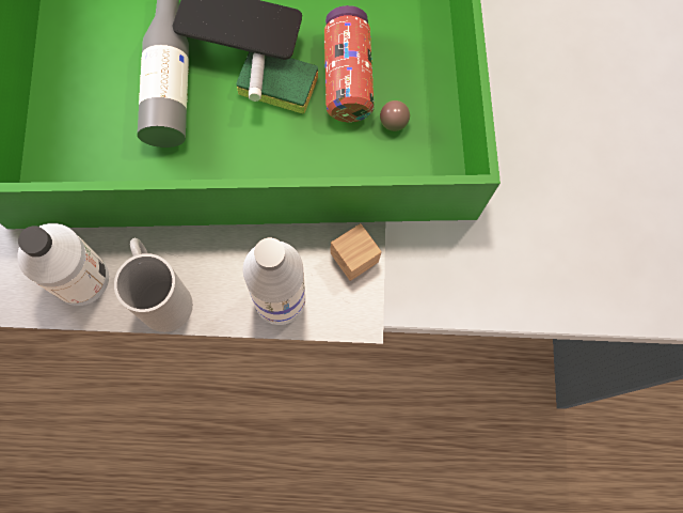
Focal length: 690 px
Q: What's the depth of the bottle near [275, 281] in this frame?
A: ~70.2 cm
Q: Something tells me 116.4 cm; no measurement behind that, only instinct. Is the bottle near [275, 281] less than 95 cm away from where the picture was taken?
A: Yes
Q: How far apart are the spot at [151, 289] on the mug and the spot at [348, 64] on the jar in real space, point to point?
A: ~37.7 cm
